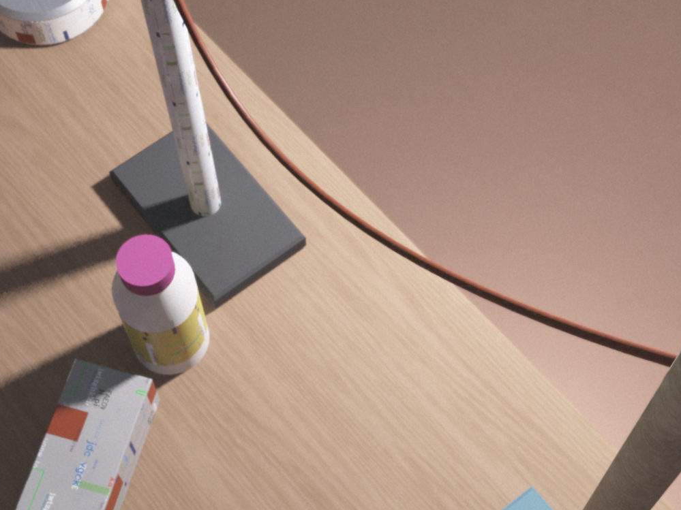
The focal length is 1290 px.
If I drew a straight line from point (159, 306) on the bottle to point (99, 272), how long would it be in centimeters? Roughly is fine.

12cm.

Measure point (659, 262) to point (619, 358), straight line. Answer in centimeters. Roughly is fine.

13cm.

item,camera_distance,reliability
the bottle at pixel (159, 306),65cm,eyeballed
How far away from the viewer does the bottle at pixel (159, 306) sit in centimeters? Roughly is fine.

69cm.

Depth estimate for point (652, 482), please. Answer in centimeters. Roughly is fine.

43cm.

